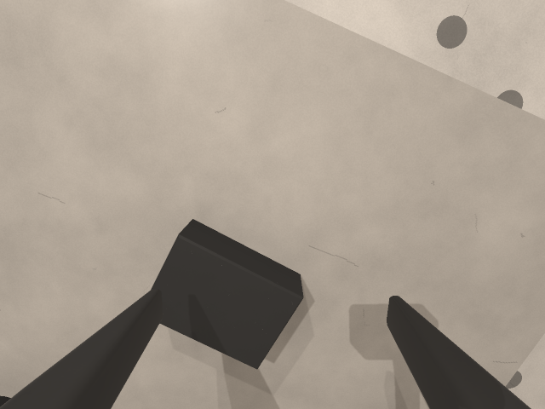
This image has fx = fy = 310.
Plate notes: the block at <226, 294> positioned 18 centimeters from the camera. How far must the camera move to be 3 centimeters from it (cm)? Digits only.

15

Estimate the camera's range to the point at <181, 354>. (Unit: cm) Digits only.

22.9

